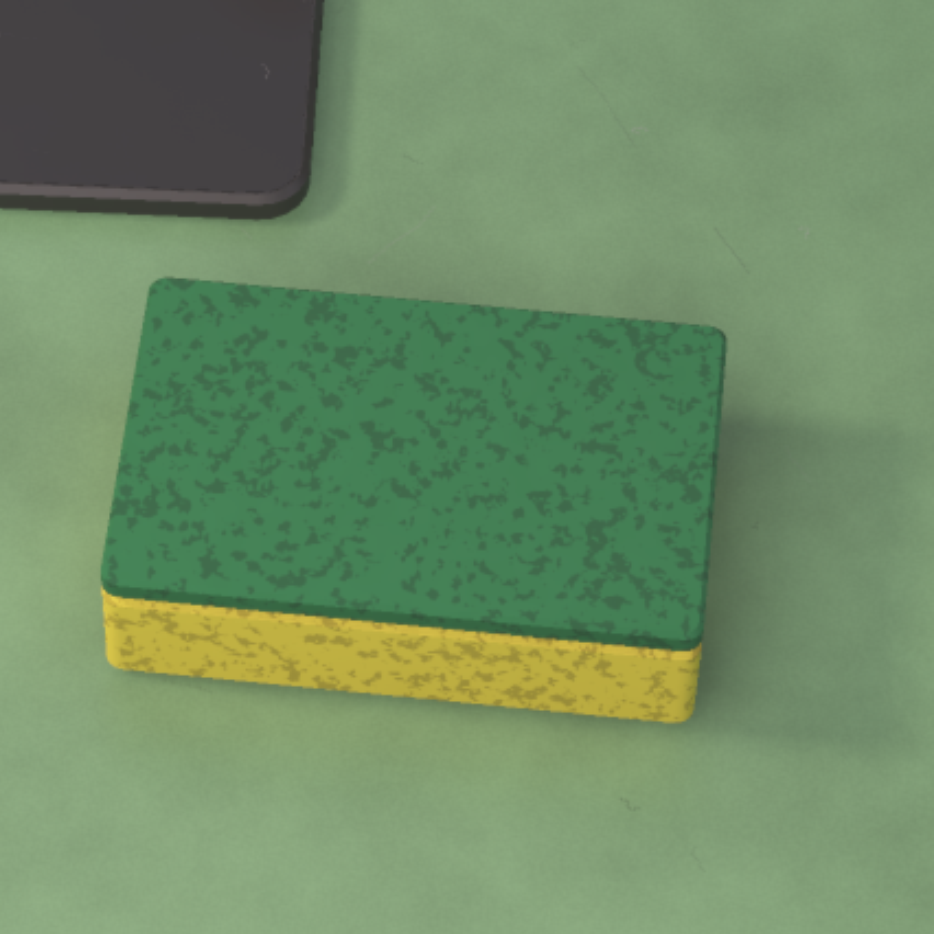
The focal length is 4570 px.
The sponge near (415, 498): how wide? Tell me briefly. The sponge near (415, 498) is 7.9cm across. The answer is 7.9cm.
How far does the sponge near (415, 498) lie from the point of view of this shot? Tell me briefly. The depth is 87.1cm.
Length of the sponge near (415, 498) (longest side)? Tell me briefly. 11.3cm end to end.
